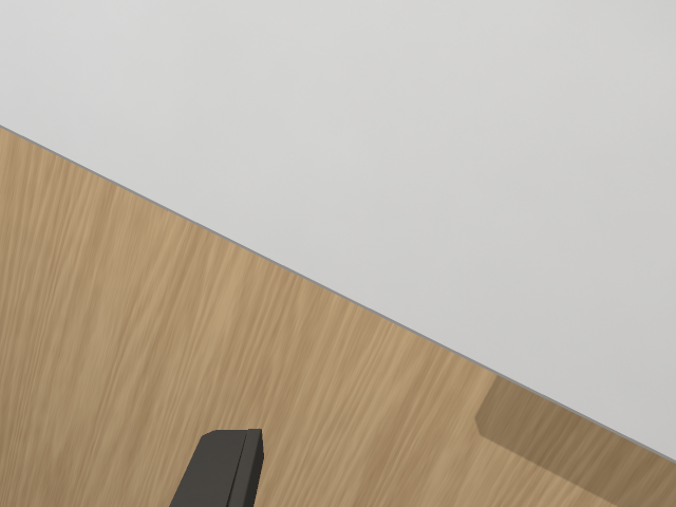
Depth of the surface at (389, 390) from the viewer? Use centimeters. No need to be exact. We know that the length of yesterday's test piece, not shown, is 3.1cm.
99
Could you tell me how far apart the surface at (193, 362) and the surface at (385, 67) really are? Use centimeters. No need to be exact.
97
